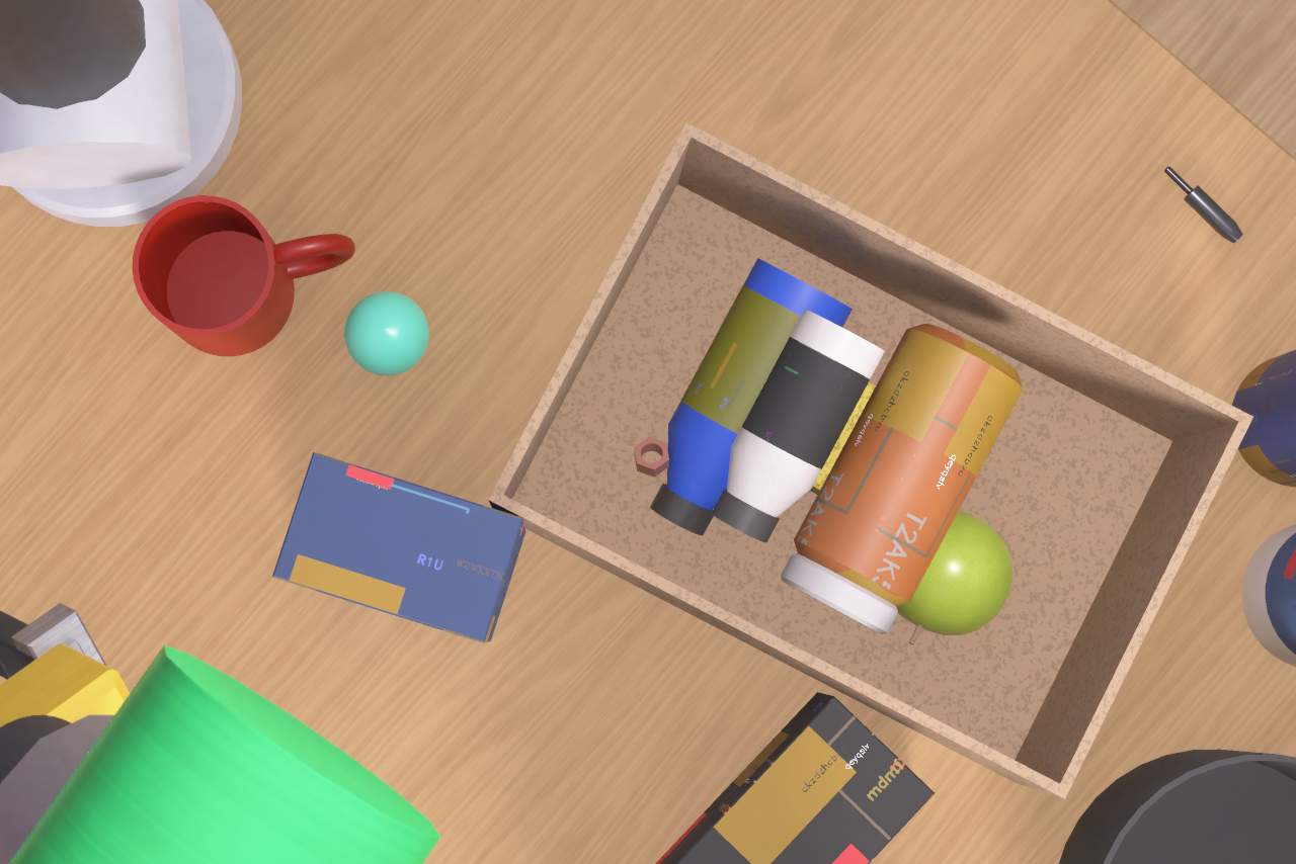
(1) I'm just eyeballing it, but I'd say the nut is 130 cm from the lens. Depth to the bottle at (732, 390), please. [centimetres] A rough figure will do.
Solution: 113 cm
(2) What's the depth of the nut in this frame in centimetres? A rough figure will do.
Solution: 115 cm
